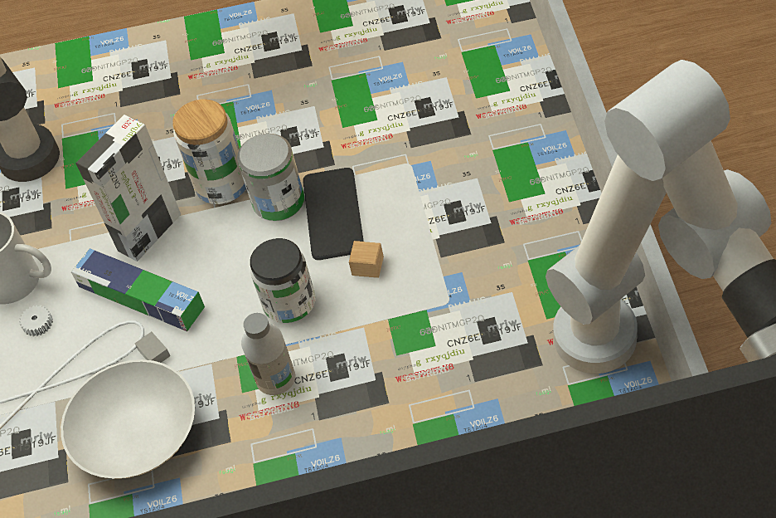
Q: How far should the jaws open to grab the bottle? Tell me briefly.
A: Looks like 5 cm.
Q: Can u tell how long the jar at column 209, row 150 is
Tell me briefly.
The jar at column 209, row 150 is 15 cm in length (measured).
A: 15 cm.
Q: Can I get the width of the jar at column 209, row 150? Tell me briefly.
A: 7 cm
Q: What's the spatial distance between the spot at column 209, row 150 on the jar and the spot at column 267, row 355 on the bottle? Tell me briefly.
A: Straight line: 32 cm.
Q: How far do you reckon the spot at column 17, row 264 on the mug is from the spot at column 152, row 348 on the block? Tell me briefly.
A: It comes to 21 cm.
